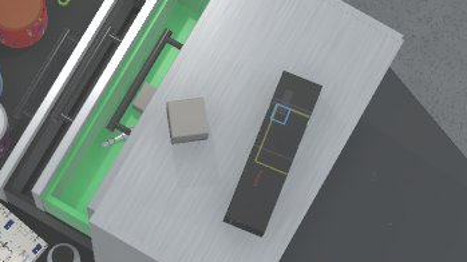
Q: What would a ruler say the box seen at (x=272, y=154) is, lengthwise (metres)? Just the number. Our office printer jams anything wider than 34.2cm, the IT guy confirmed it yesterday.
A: 0.18
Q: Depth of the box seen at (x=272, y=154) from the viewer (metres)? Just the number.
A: 1.98
